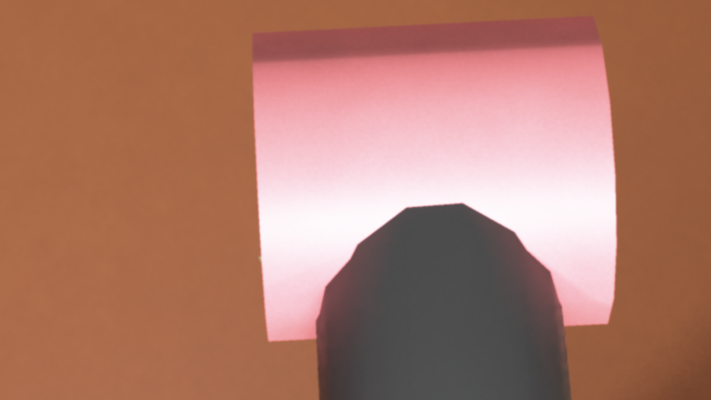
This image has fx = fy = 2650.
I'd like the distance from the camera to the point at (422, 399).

58.7 cm

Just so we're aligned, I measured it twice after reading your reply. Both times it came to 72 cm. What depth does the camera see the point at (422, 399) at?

72 cm

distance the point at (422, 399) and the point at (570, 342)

159.2 cm

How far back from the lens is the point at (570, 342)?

230.1 cm

